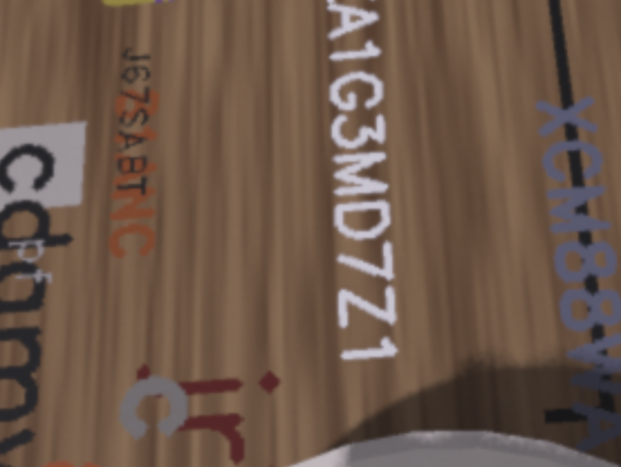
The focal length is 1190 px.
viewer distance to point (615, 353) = 248 mm
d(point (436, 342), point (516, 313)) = 18 mm
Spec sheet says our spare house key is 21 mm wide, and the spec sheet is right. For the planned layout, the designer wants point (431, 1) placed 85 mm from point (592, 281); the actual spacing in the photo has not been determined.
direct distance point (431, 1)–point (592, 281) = 80 mm
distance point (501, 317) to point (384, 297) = 26 mm
